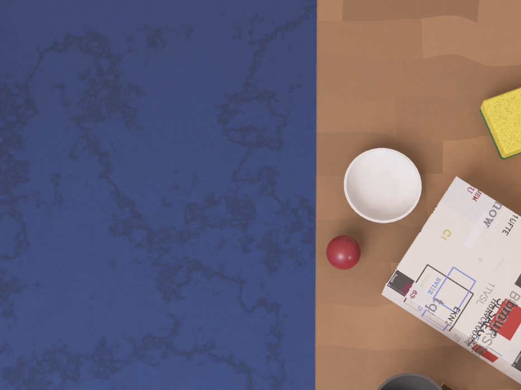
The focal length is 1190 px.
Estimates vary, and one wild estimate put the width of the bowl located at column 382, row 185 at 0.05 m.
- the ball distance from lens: 1.34 m
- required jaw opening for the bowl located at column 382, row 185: 0.09 m
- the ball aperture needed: 0.04 m
